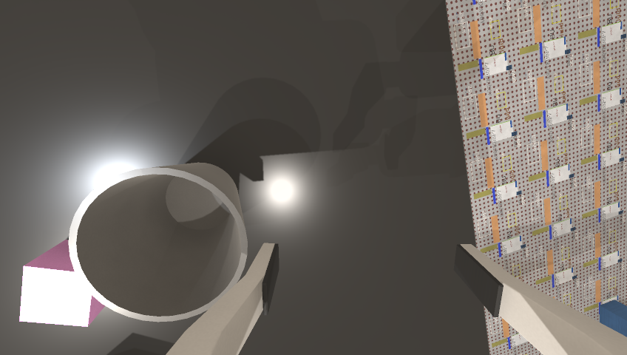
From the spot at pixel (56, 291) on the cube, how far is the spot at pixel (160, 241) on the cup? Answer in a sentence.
A string stretched from the spot at pixel (56, 291) on the cube to the spot at pixel (160, 241) on the cup would measure 0.065 meters.
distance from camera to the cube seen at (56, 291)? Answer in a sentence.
The range from the camera to the cube seen at (56, 291) is 0.174 meters.
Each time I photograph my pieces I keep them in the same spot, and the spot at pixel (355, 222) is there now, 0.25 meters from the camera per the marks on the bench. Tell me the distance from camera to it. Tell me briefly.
The depth of the spot at pixel (355, 222) is 0.25 meters.
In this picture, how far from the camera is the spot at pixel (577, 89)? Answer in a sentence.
The camera sees the spot at pixel (577, 89) at a depth of 1.199 meters.
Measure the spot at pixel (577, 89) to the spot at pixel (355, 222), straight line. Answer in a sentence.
The distance from the spot at pixel (577, 89) to the spot at pixel (355, 222) is 1.485 meters.
